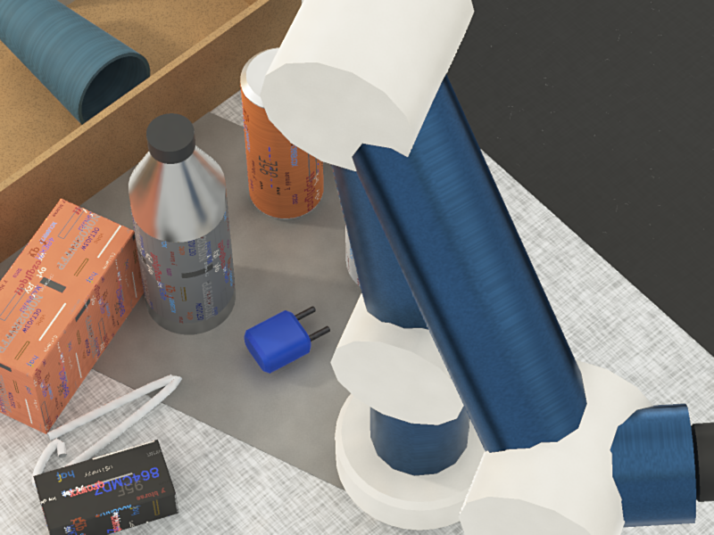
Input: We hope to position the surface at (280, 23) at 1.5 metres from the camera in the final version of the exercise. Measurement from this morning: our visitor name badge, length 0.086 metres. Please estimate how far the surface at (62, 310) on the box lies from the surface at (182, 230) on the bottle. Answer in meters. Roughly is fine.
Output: 0.1 metres.
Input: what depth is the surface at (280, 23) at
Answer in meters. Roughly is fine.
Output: 1.7 metres.
